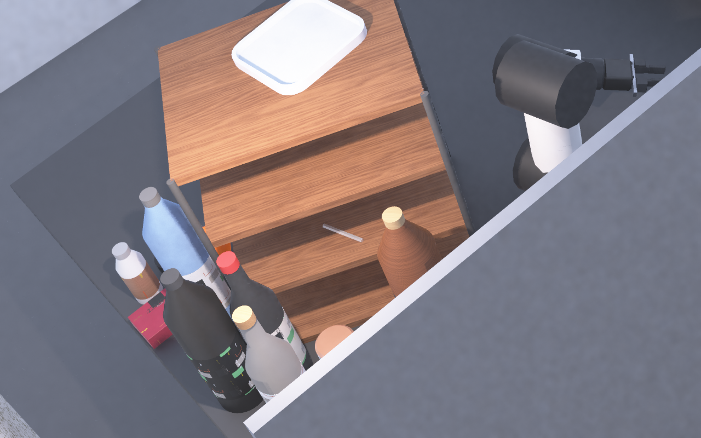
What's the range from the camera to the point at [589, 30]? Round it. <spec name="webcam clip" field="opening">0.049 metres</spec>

2.4 metres

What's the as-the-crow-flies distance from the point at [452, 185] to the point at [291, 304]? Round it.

0.4 metres

